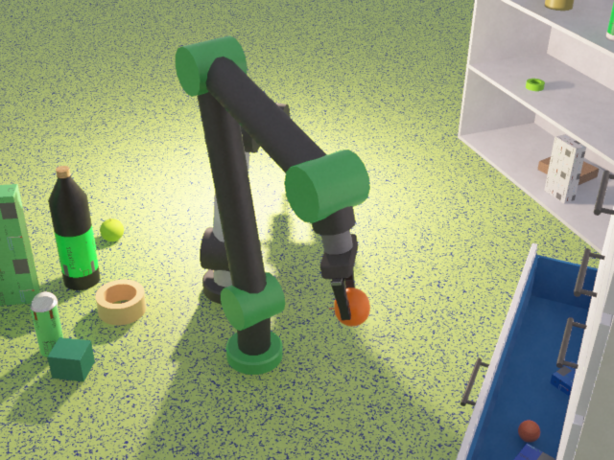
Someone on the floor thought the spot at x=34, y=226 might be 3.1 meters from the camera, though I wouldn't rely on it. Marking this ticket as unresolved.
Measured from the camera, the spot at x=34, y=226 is 2.2 meters away.
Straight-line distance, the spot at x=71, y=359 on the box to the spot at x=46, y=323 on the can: 0.1 meters.
